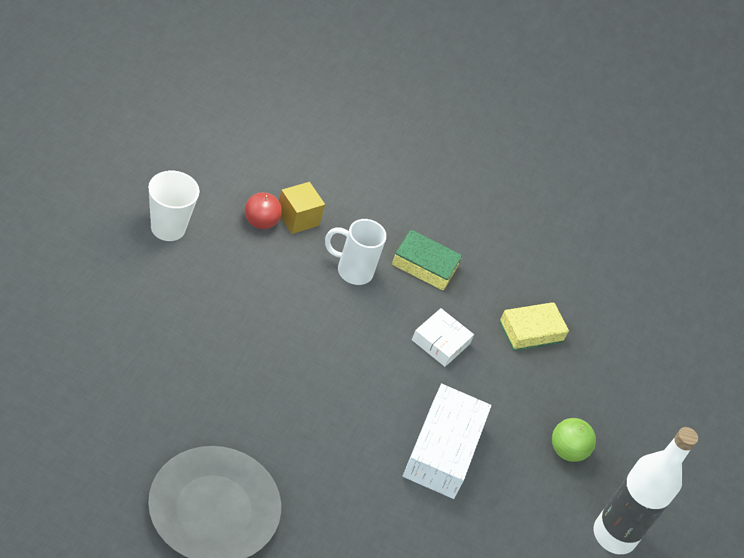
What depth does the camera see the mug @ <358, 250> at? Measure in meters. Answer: 2.29
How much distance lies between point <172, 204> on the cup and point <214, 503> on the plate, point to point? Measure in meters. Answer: 0.59
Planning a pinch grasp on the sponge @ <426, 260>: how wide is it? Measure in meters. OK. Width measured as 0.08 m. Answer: 0.08
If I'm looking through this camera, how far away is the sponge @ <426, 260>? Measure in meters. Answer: 2.52
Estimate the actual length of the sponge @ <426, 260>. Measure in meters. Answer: 0.12
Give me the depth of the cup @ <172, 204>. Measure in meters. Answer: 2.48
